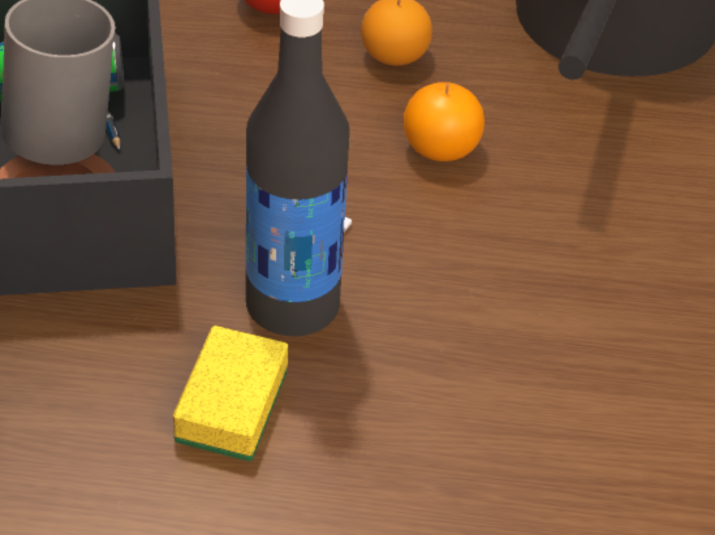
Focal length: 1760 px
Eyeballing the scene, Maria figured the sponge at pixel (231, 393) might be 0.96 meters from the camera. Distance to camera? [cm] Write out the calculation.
Physical size ≈ 6.5 cm
Edge pixels: (190, 376), (272, 408)
Size in the image = √((272 − 190)² + (408 − 376)²) = 88 px
Depth = focal length × physical size / size in the image = 1760 × 6.5 / 88 = 130.0 cm
